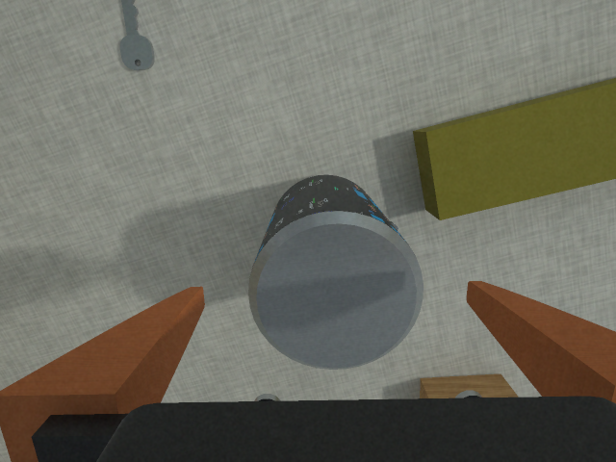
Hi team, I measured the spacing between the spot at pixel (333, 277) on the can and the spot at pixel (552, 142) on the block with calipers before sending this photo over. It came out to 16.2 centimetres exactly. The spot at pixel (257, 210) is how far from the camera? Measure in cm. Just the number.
25

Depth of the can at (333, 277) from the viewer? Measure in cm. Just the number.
14.5

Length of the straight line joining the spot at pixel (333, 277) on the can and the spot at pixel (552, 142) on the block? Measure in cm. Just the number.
16.2

